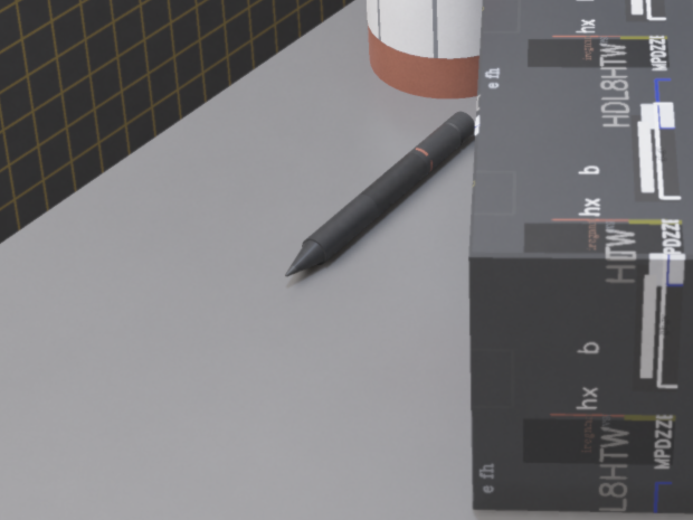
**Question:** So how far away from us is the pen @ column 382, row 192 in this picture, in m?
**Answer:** 0.644 m

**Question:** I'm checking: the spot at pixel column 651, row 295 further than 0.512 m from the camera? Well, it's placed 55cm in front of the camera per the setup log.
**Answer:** yes

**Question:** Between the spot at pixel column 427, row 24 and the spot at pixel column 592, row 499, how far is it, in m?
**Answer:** 0.217 m

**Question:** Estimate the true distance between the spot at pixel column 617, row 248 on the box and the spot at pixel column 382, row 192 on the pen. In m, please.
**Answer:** 0.171 m

